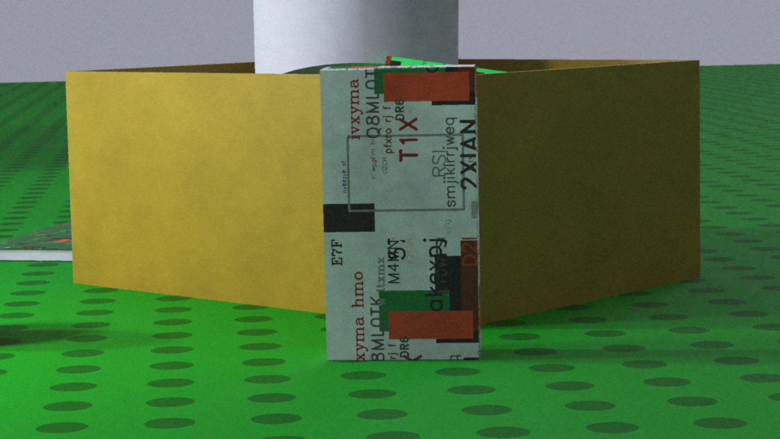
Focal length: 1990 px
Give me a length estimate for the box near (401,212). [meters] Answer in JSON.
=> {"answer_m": 0.18}
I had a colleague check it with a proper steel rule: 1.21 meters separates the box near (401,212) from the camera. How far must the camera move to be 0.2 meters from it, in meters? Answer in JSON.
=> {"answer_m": 1.01}
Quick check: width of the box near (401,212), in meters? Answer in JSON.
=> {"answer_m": 0.09}
